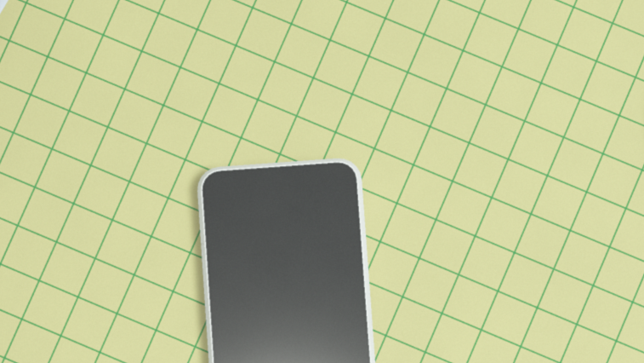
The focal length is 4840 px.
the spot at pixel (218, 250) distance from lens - 2.01 m
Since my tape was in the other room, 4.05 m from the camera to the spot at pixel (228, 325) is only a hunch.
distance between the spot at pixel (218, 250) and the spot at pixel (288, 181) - 0.04 m
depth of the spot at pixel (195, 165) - 2.02 m
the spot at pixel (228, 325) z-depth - 2 m
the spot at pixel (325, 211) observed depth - 2.01 m
